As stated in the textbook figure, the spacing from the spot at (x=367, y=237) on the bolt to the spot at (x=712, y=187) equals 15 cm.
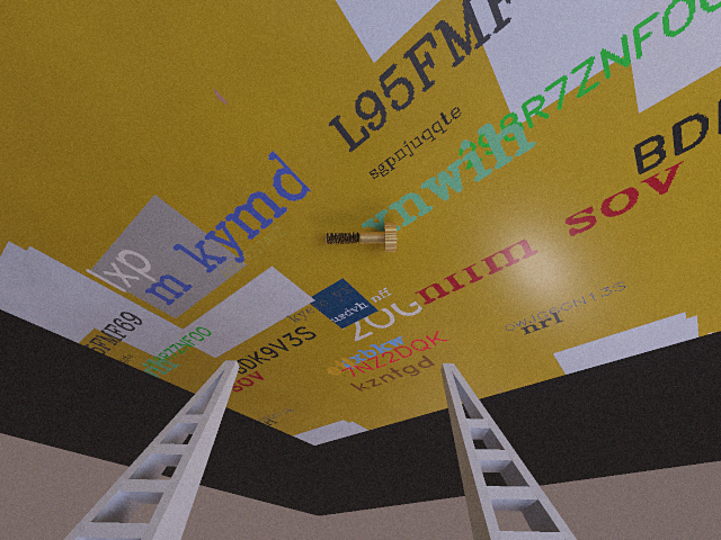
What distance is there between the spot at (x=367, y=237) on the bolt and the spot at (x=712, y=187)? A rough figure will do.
15 cm.
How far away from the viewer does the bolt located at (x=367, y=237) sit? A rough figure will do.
13 cm.
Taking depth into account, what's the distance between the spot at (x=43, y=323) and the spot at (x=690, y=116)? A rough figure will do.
37 cm.
